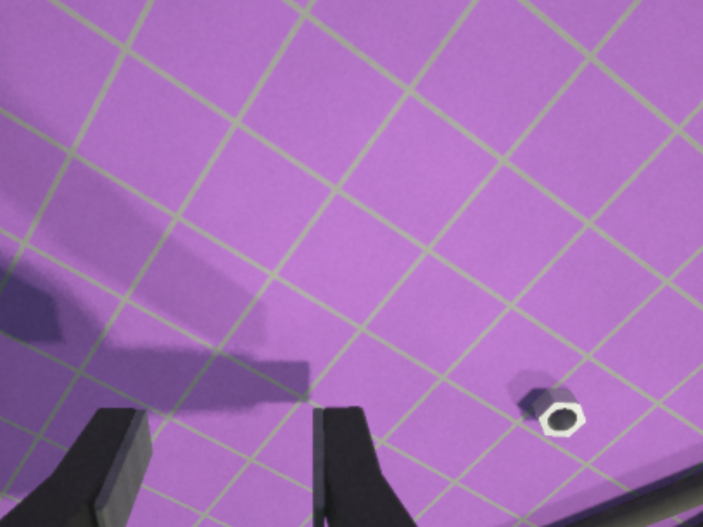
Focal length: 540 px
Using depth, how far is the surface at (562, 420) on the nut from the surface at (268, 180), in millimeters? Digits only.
90
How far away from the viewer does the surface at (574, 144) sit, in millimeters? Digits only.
108
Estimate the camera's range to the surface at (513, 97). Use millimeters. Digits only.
103
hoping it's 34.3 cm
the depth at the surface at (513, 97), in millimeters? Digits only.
103
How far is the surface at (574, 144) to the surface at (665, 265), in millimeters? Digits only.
36
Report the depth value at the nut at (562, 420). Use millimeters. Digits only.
135
